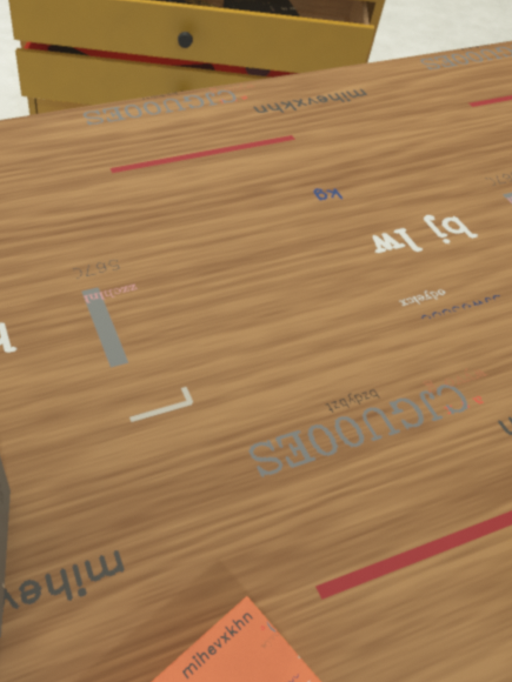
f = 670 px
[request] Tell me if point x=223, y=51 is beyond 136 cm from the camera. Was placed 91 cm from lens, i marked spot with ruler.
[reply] nope
